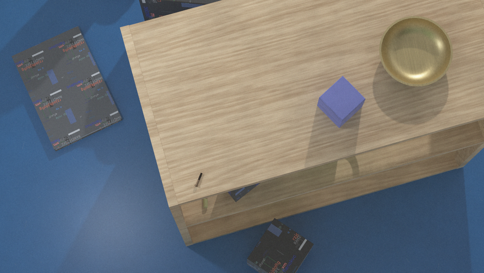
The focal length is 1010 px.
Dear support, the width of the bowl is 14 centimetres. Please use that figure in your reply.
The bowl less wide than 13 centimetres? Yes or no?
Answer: No.
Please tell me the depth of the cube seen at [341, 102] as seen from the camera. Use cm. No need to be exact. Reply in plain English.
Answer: The depth of the cube seen at [341, 102] is 189 centimetres.
